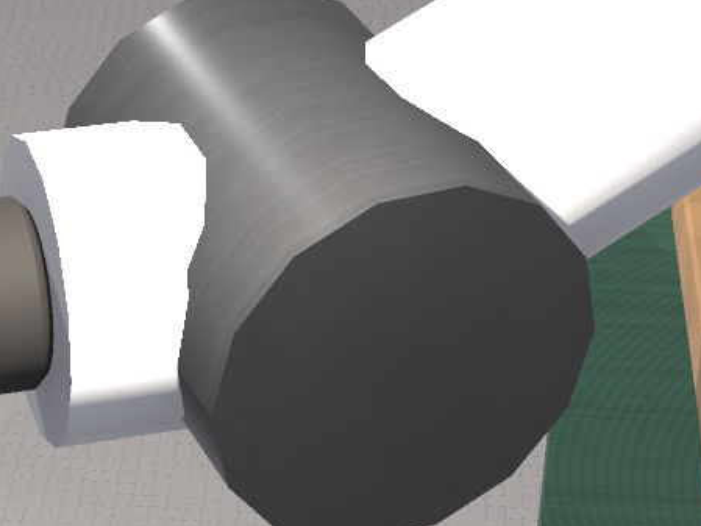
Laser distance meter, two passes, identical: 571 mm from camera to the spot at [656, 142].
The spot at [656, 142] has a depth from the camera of 571 mm.
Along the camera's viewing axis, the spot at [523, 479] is 2106 mm out.
